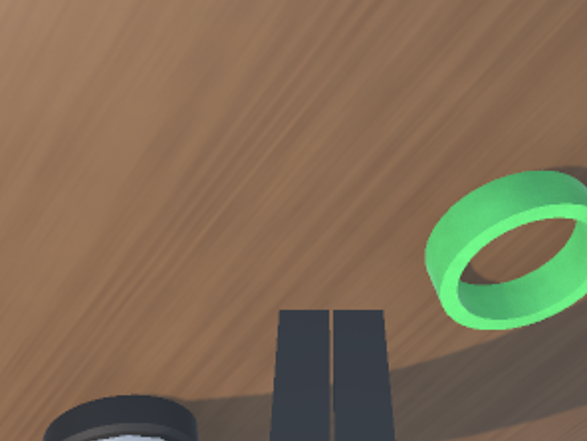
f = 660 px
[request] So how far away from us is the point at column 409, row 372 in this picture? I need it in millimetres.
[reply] 428 mm
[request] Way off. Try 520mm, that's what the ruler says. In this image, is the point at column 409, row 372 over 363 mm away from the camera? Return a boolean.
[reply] true
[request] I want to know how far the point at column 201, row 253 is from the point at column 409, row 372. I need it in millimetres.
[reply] 217 mm
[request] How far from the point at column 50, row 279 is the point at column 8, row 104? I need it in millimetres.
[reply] 119 mm
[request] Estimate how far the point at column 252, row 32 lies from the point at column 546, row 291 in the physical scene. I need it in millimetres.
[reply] 275 mm
